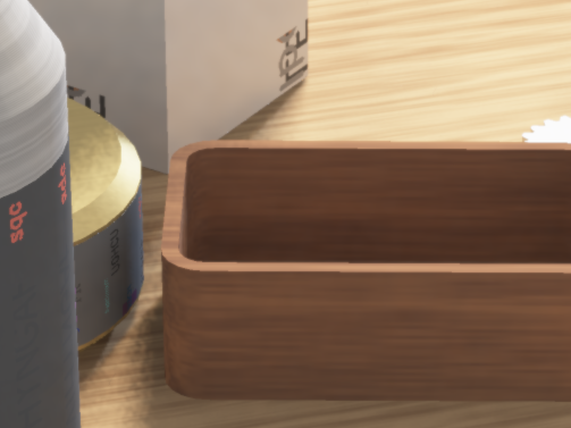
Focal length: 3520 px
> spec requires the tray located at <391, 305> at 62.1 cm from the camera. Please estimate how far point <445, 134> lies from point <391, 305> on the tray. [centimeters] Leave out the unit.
12.6
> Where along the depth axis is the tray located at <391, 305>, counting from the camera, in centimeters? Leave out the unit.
74.4
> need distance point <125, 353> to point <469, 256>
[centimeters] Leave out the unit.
8.4
